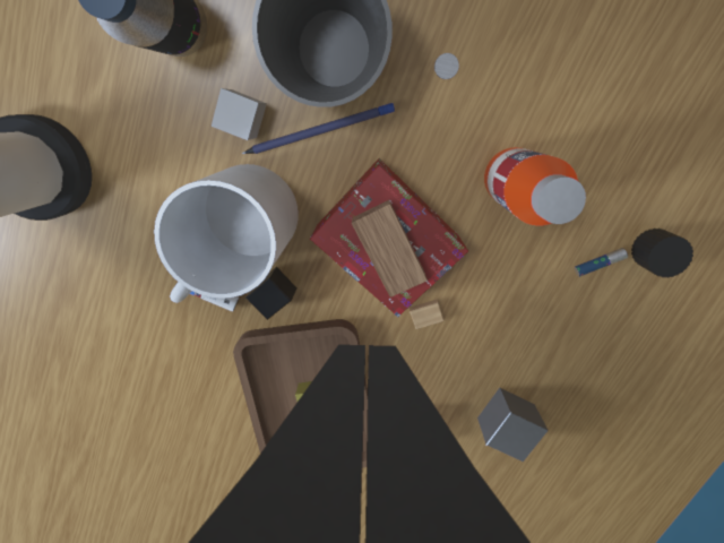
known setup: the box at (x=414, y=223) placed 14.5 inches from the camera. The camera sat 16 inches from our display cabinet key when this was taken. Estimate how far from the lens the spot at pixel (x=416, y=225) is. 14.5 inches.
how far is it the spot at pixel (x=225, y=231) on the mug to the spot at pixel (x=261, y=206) 4.6 inches.
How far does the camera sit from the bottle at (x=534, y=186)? 12.2 inches.
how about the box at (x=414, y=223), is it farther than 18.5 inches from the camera No.
